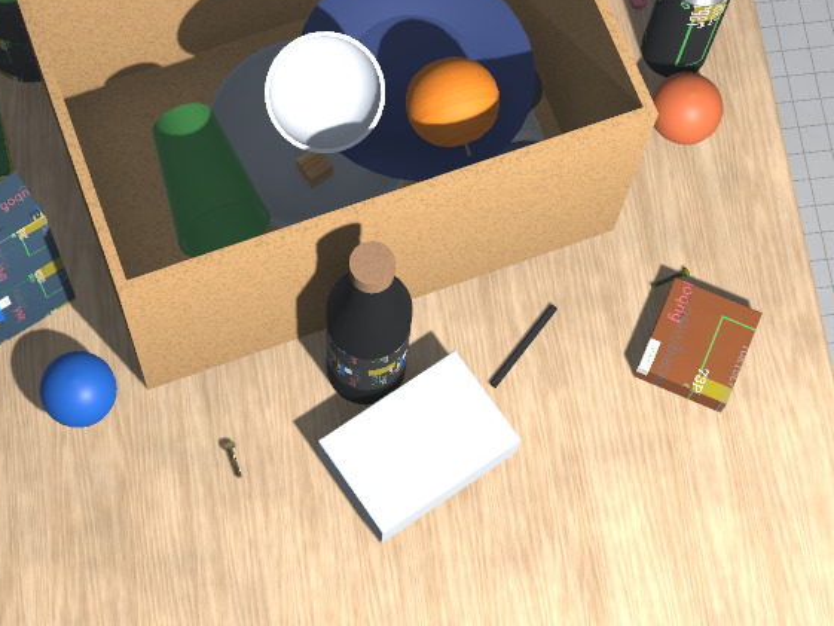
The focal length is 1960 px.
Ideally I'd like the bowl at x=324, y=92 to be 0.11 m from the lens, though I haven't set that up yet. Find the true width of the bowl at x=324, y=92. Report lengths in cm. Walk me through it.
Distance from the camera ~ 138.0 cm
Edges: (265, 92), (384, 92)
Span in the image = 384 - 265 = 119 px
Actual span = distance from the camera * span in the image / focal length = 138.0 * 119 / 1960 = 8.4 cm
